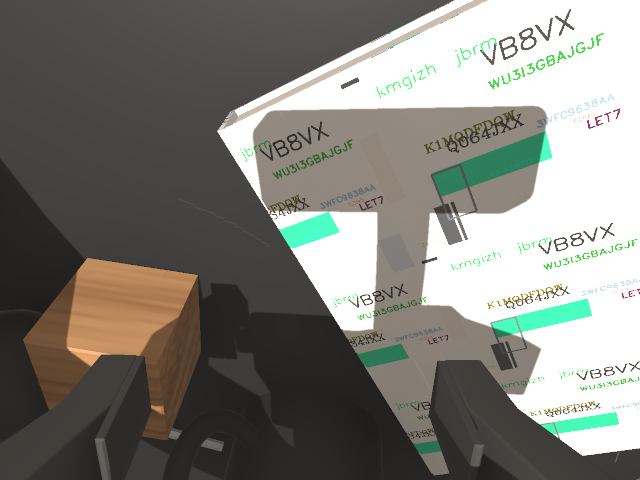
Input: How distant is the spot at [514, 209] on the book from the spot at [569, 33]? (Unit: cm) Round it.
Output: around 5 cm
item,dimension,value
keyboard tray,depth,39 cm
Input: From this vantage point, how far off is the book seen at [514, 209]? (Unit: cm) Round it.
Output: around 14 cm
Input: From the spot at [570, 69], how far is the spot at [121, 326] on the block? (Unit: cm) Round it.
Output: around 16 cm
